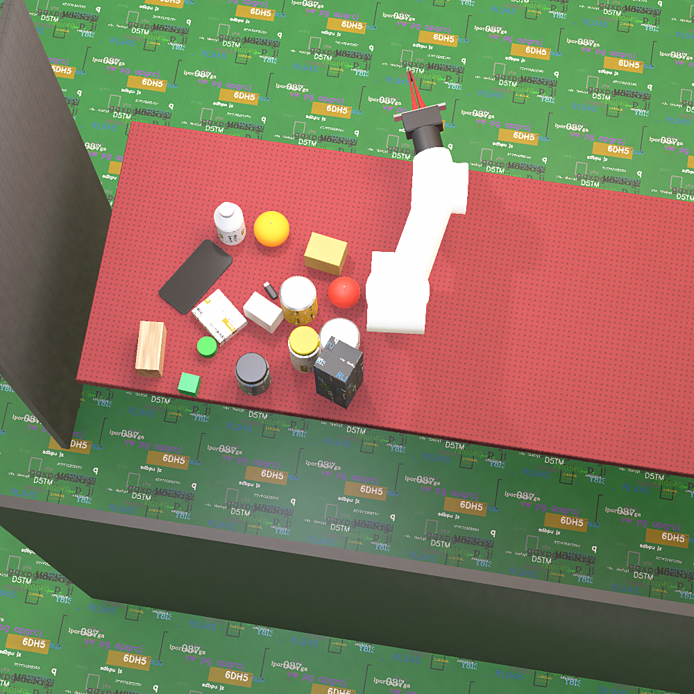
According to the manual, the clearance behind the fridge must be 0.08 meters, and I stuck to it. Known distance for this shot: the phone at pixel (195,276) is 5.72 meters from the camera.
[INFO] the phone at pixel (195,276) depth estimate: 5.72 meters
